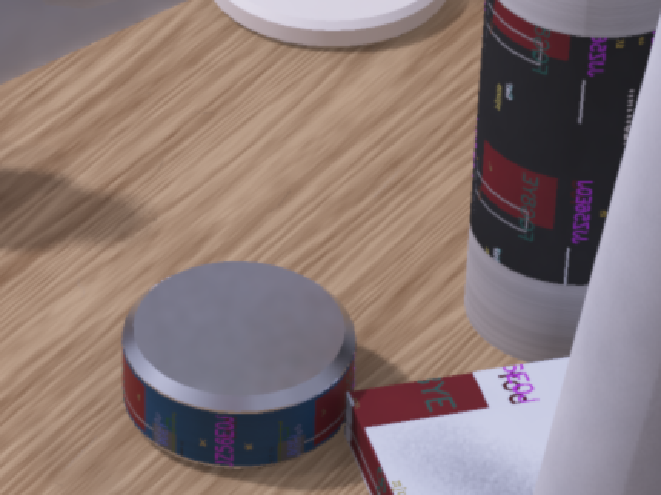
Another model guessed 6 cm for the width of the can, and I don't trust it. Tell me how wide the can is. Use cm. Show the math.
Distance ≈ 127.4 cm
Endpoints: (123, 365), (354, 365)
Apparent size = 354 − 123 = 231 px
Focal length ≈ 3540 px
True size = distance × apparent size / focal length = 127.4 × 231 / 3540 = 8.3 cm
